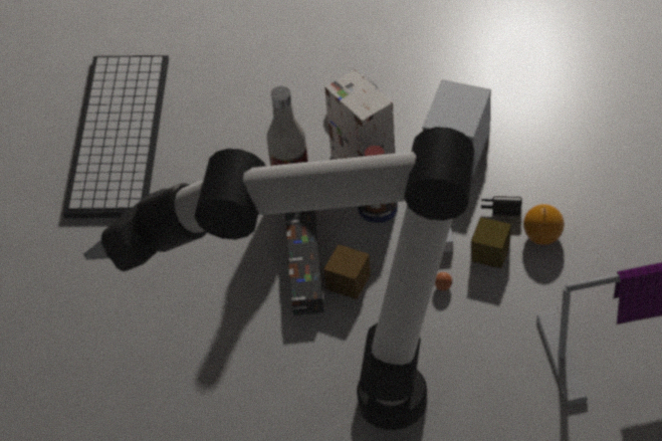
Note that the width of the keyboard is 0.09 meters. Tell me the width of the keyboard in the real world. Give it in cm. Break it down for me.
True size ≈ 9.0 cm (as stated)
No estimate is needed, so the answer is 9.0 cm.
